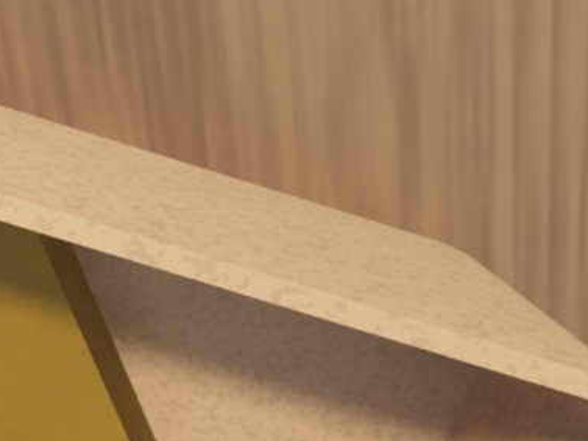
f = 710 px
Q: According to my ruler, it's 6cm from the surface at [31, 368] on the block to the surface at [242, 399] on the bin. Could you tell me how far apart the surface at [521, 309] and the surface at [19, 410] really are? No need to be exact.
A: 11cm
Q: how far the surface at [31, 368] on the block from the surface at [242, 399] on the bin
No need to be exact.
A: 6cm
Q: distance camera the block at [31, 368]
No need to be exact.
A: 16cm
